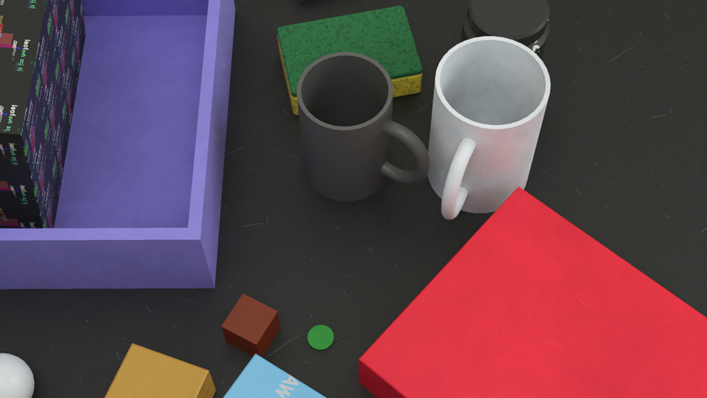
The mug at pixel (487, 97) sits 78 centimetres from the camera.
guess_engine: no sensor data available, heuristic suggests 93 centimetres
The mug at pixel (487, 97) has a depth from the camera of 78 centimetres.
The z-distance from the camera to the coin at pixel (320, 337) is 73 centimetres.
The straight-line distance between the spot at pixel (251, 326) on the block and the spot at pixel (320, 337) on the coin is 5 centimetres.
